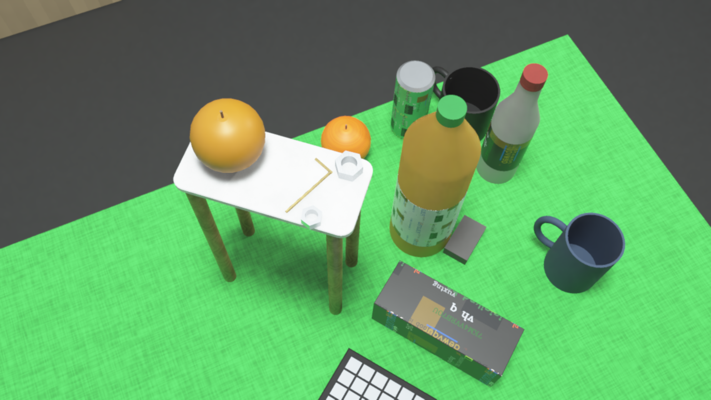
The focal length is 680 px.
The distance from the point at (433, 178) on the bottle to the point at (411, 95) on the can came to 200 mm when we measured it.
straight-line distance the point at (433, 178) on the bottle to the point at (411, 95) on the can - 200 mm.
